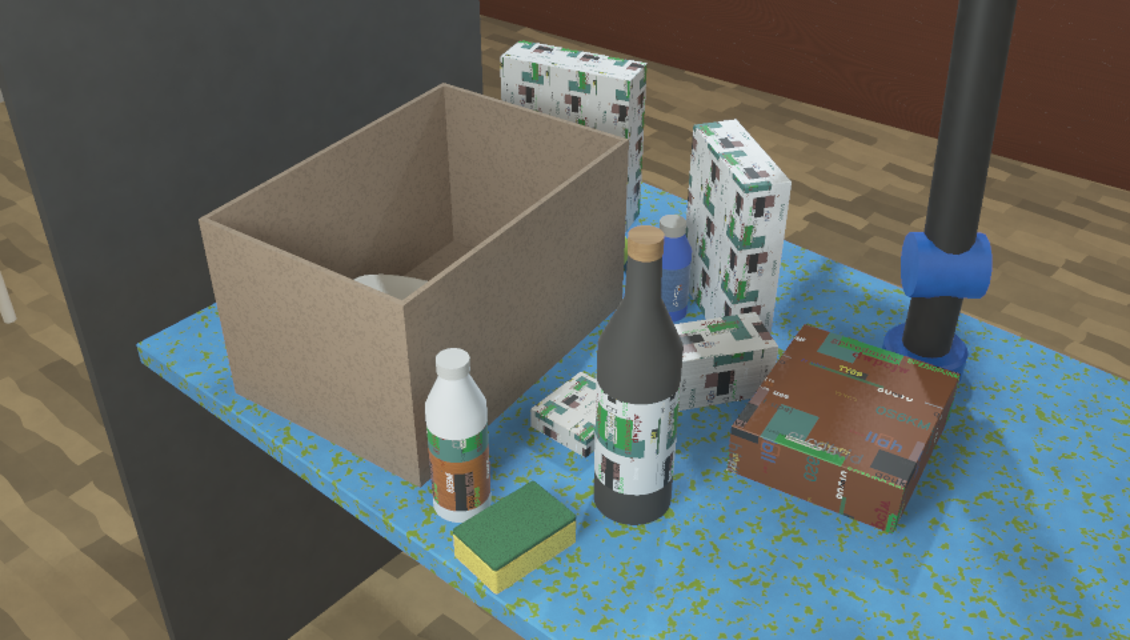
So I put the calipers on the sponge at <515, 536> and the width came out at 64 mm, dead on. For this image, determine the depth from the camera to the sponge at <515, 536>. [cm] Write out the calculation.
Physical span ≈ 6.4 cm (as stated)
Edge pixels: (494, 504), (536, 567)
Apparent span = sqrt((536 - 494)^2 + (567 - 504)^2) = 76 px
Focal length ≈ 1150 px
Distance from the camera = focal length * physical span / apparent span = 1150 * 6.4 / 76 = 96.8 cm
